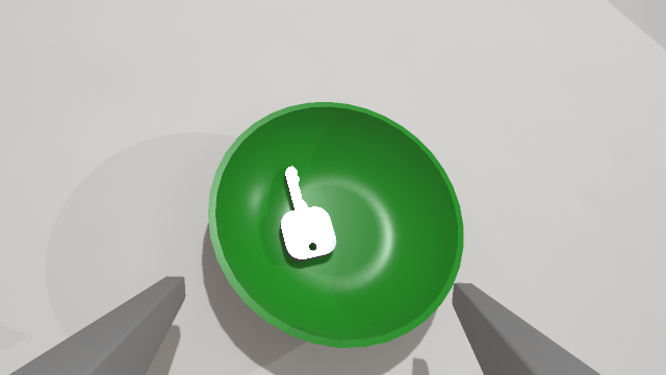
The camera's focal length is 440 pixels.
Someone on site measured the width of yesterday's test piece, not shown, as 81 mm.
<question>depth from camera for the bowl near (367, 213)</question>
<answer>The camera is 231 mm from the bowl near (367, 213).</answer>
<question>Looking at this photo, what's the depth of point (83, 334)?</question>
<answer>Somewhere near 119 mm.</answer>
